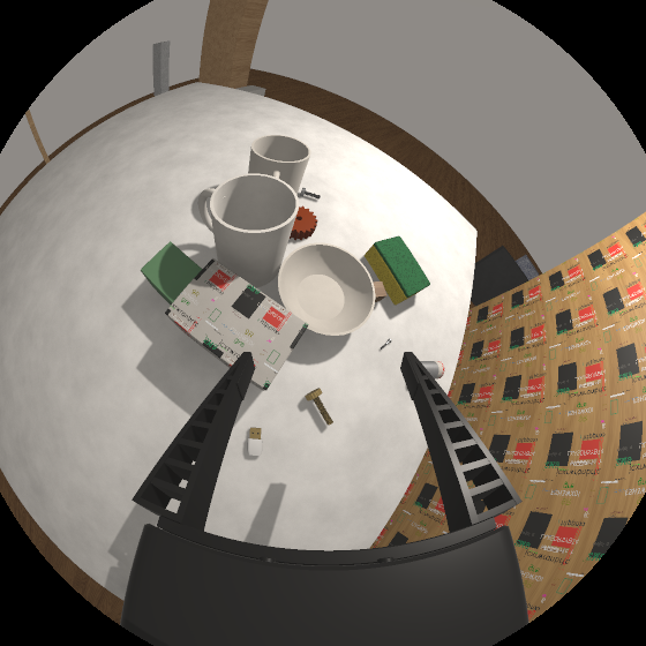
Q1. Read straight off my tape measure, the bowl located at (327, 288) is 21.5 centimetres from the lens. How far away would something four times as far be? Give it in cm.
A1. 86 centimetres

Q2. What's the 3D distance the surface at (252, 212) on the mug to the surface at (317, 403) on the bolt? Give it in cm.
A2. 17.2 centimetres

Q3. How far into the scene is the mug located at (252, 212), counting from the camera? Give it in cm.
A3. 17.8 centimetres

